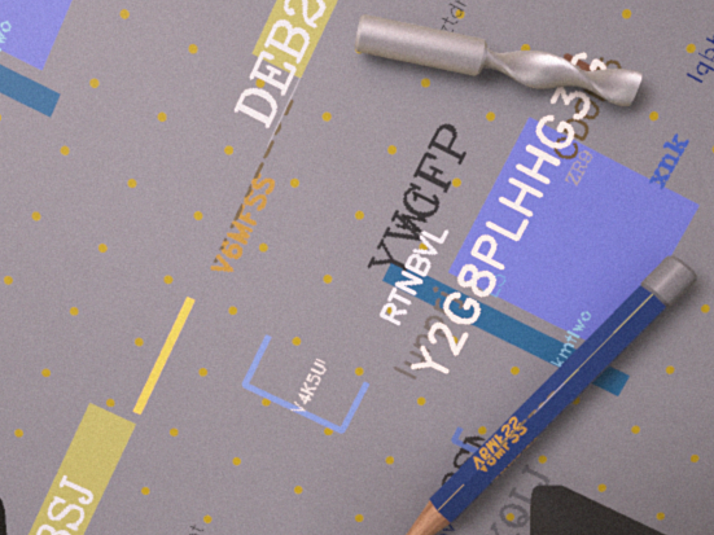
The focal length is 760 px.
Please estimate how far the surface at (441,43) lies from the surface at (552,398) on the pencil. About 99 mm
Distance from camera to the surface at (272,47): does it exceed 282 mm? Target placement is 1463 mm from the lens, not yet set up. Nope
